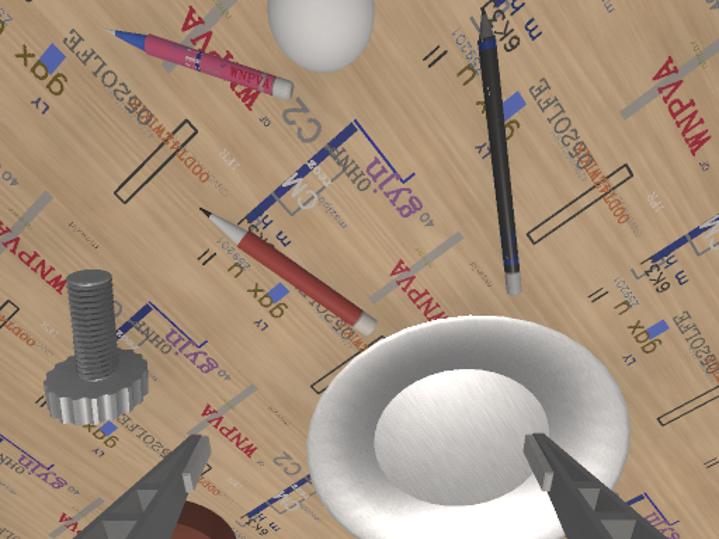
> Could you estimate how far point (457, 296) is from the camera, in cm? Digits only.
22.7
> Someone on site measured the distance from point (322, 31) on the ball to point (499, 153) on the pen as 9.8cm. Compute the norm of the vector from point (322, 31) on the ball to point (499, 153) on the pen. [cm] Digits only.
9.8
